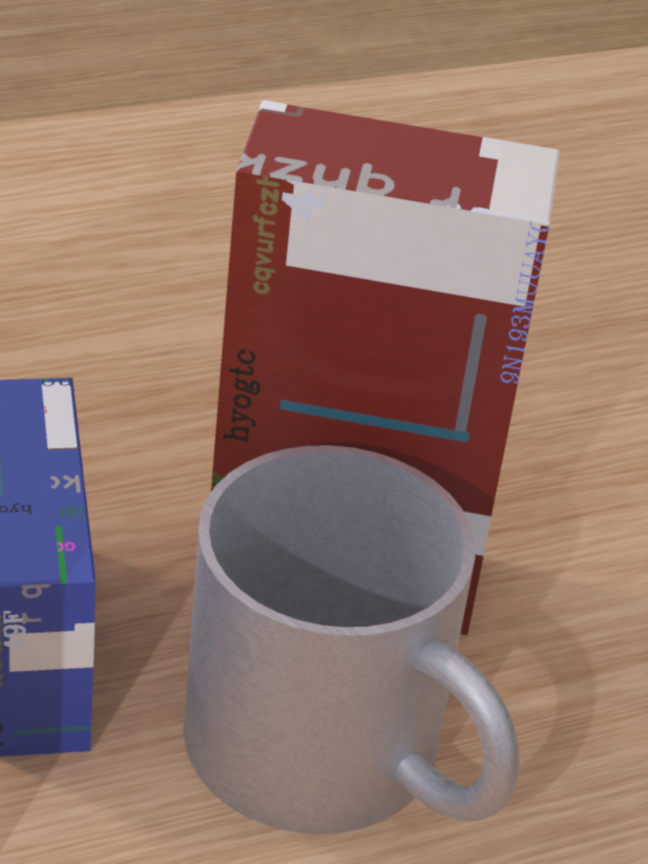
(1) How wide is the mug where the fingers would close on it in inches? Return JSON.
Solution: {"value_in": 3.1}
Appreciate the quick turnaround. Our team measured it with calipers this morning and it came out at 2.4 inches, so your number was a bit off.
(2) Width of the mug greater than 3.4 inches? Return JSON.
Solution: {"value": false}
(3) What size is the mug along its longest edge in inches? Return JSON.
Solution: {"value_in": 3.4}
